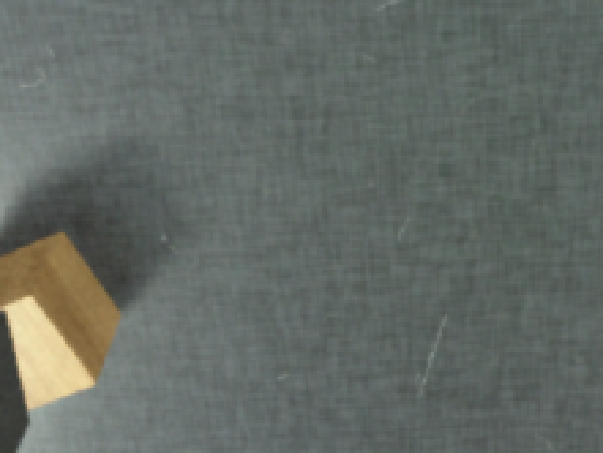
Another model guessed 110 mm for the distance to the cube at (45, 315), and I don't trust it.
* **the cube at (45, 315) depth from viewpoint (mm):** 327
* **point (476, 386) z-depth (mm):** 375
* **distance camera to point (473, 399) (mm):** 378
